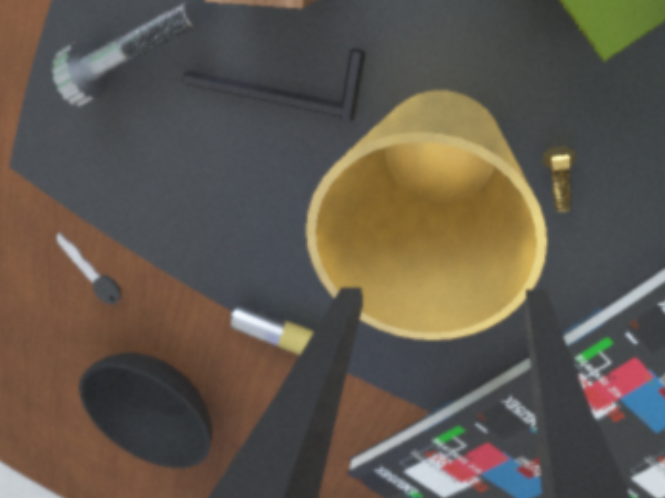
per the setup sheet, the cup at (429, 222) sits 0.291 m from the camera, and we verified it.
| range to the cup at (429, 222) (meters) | 0.291 |
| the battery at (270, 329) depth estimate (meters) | 0.359 |
